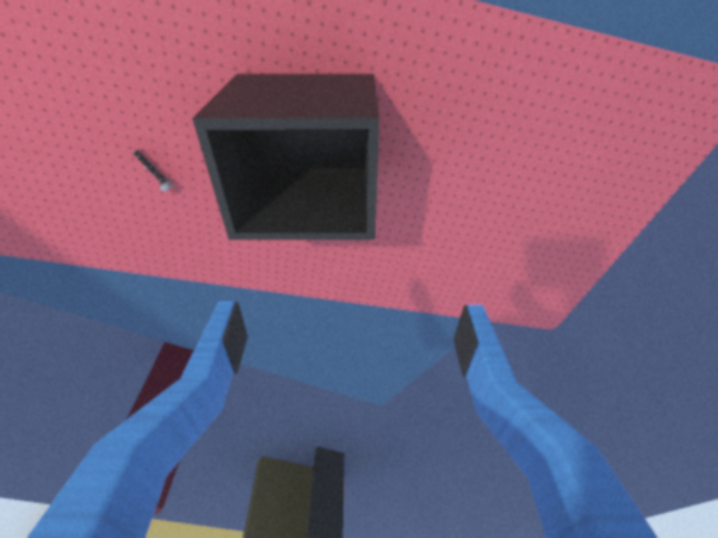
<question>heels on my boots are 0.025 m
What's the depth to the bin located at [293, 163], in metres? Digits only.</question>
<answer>0.275</answer>
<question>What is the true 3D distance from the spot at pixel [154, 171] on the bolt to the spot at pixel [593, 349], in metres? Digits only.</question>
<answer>1.967</answer>
